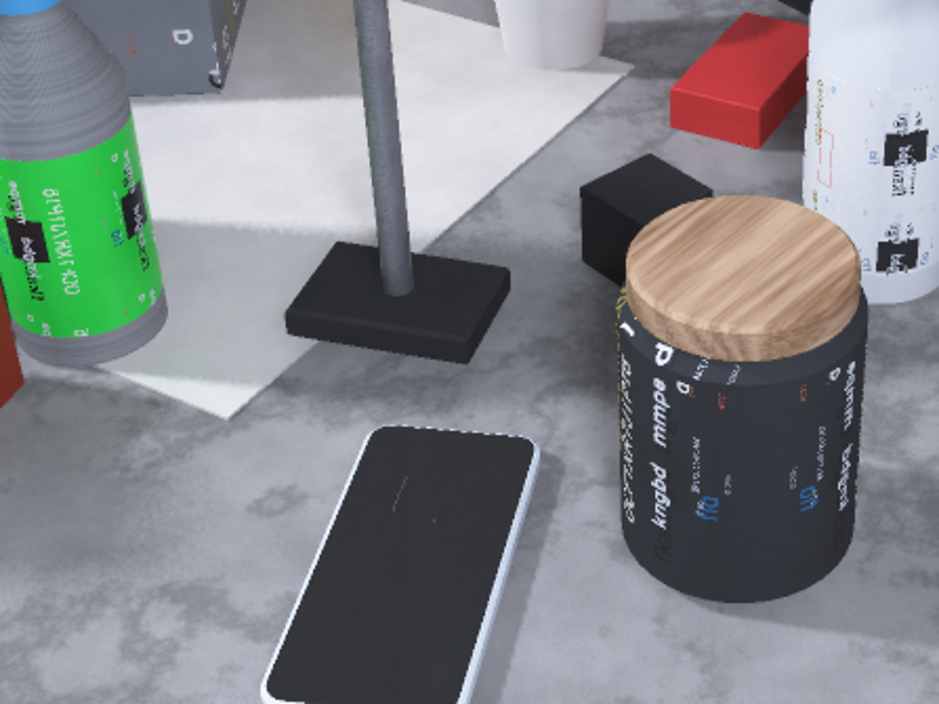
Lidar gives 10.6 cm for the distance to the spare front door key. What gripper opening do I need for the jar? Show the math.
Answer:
Distance from the camera ≈ 62.5 cm
Opposite edges: (618, 399), (862, 399)
Apparent span = 862 − 618 = 244 px
Focal length ≈ 1870 px
Actual span = distance from the camera × apparent span / focal length = 62.5 × 244 / 1870 = 8.2 cm
